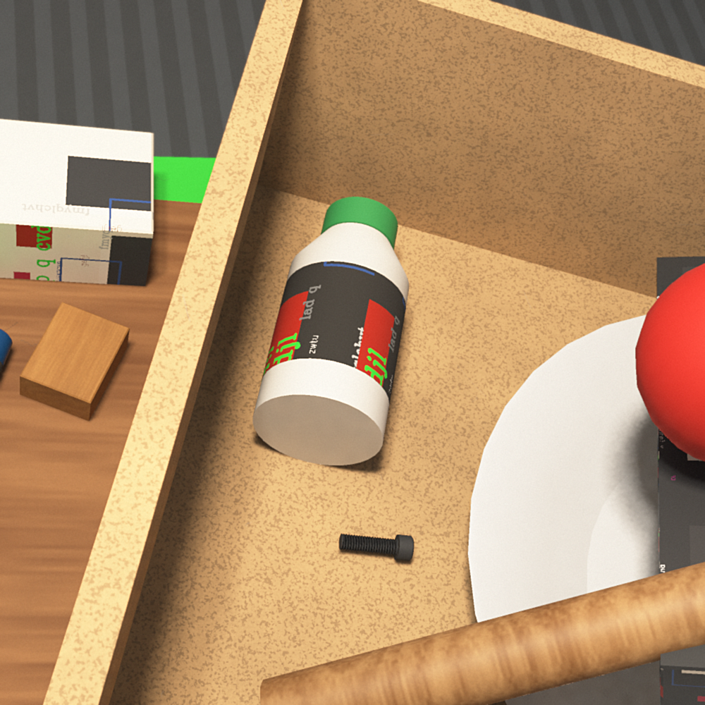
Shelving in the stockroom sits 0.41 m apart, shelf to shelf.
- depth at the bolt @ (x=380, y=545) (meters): 0.419
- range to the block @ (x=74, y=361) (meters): 0.424
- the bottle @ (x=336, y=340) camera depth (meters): 0.412
